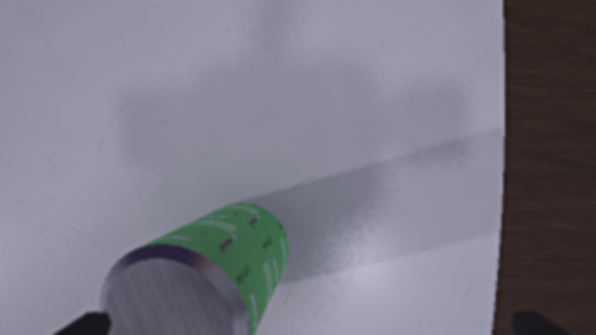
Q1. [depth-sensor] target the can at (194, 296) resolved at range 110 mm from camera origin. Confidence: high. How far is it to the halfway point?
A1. 55 mm

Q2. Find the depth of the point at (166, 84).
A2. Around 212 mm

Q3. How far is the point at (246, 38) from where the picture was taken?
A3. Around 208 mm

